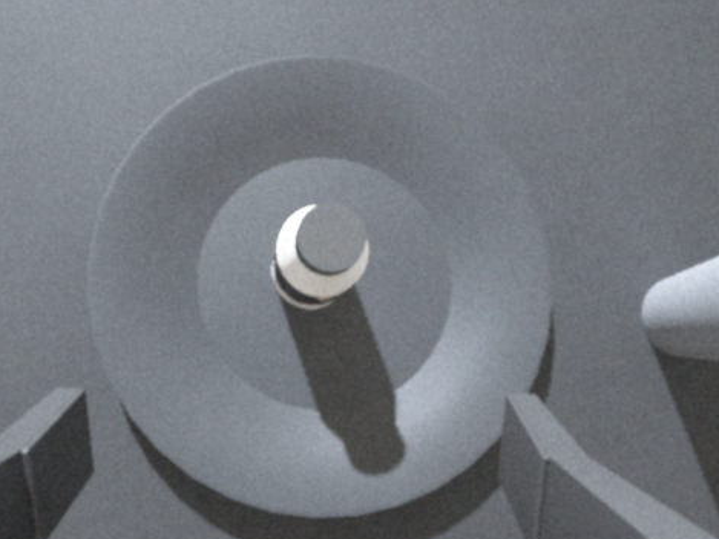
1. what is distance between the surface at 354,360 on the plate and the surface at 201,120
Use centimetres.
A straight line from the surface at 354,360 on the plate to the surface at 201,120 would be 15.5 cm long.
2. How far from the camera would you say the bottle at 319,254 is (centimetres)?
The camera is separated from the bottle at 319,254 by 27.1 cm.
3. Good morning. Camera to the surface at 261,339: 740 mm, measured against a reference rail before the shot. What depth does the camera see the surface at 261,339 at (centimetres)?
The surface at 261,339 is at a depth of 74 cm.
